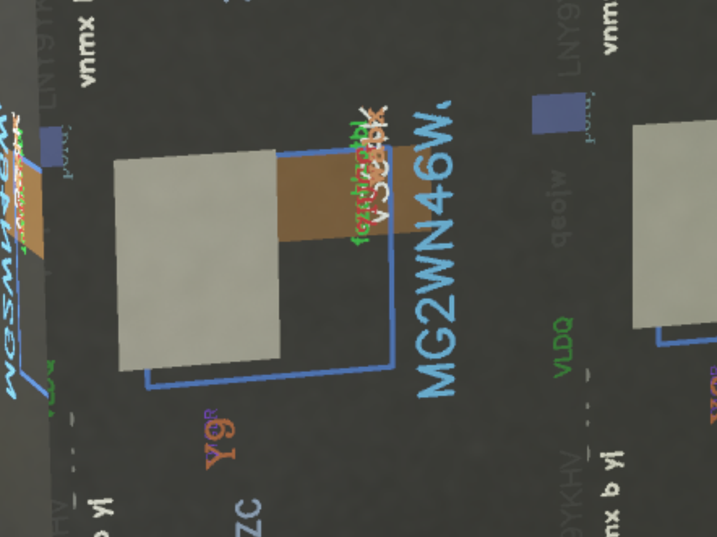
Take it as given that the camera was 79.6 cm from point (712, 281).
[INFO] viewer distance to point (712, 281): 79.6 cm
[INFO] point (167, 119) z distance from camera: 75.9 cm
